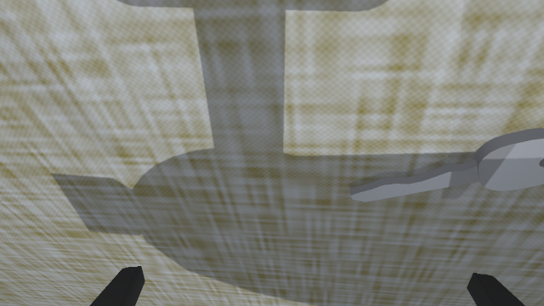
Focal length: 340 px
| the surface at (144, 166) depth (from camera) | 10.4 centimeters |
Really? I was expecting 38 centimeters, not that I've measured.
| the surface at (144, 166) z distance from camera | 10.4 centimeters |
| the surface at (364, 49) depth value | 6.8 centimeters |
